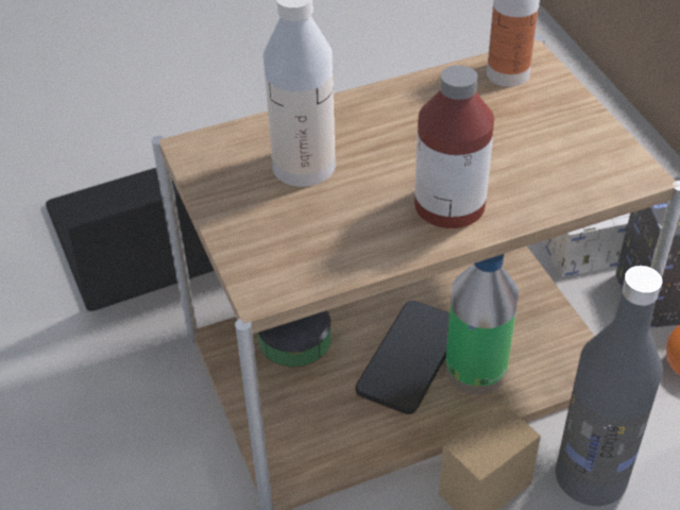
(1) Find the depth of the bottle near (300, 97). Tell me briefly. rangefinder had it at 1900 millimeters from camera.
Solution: 1900 millimeters from the camera.
